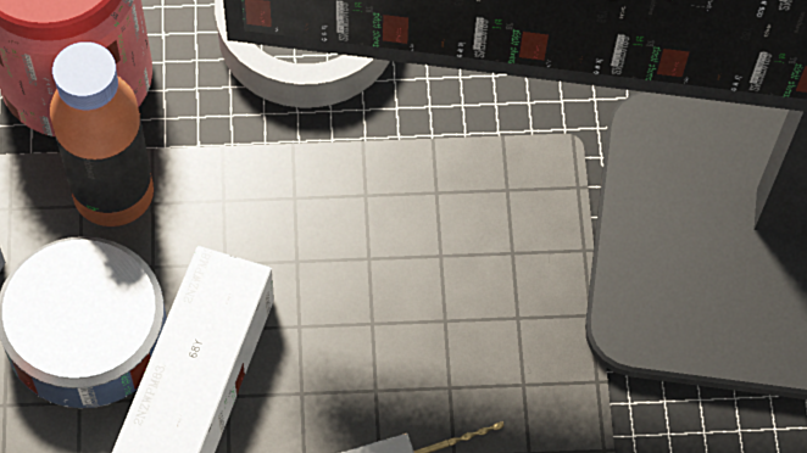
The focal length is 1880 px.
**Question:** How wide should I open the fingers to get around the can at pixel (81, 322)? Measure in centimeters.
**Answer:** 8.5 centimetres

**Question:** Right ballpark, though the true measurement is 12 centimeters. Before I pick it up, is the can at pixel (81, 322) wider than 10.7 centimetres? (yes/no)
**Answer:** yes

